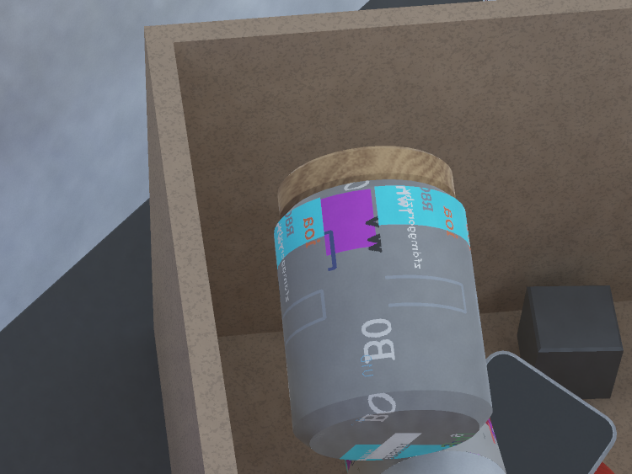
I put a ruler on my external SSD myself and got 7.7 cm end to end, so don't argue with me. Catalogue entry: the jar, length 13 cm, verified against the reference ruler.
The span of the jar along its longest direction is 13 cm.
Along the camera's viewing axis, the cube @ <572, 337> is 97.1 cm out.
